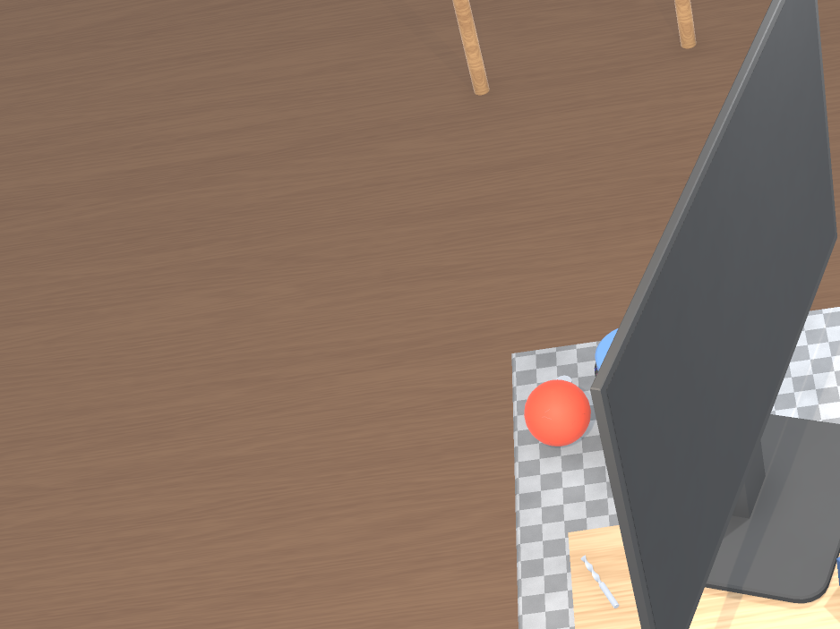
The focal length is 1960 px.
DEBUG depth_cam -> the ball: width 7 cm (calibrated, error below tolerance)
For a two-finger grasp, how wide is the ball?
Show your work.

Real size = 7.0 cm, as given
So the width is 7.0 cm.
